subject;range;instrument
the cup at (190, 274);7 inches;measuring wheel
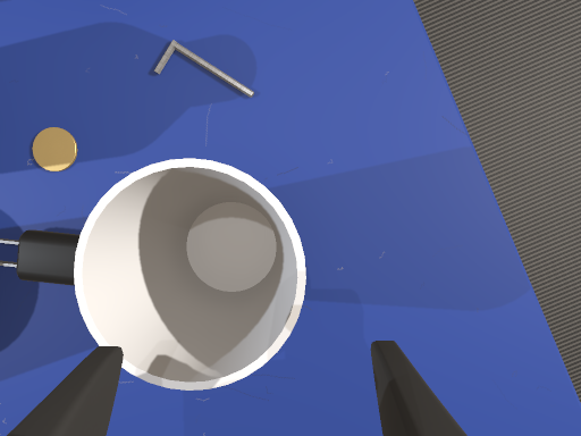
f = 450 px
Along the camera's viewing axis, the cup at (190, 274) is 7 inches out.
